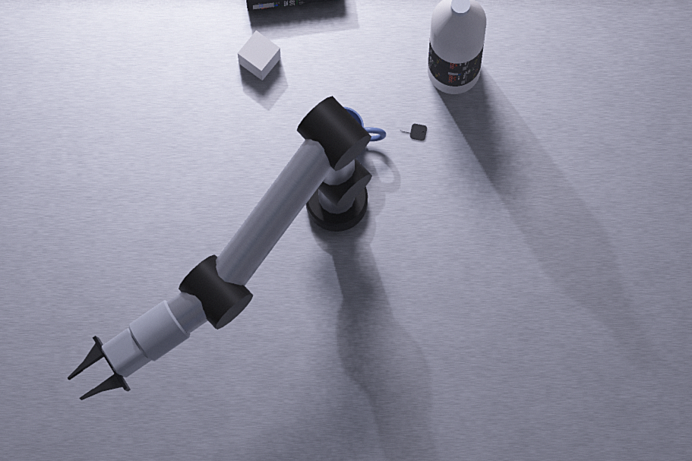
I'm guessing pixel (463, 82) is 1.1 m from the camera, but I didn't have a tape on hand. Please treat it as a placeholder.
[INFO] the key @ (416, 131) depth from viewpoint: 4.89 m
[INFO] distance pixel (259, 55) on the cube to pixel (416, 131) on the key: 0.29 m
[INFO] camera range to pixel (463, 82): 4.86 m
